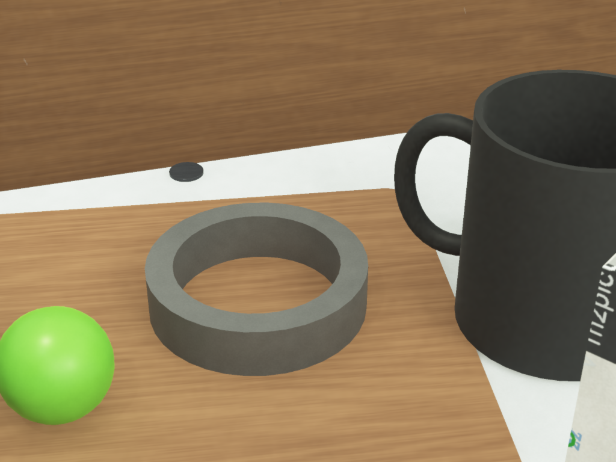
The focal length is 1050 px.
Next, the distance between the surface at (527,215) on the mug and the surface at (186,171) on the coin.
23.9 cm
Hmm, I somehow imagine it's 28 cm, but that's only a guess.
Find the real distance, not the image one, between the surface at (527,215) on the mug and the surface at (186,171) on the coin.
23.9 cm
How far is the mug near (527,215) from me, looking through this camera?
41 cm
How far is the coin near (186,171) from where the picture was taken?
59.1 cm
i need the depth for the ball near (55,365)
39.7 cm
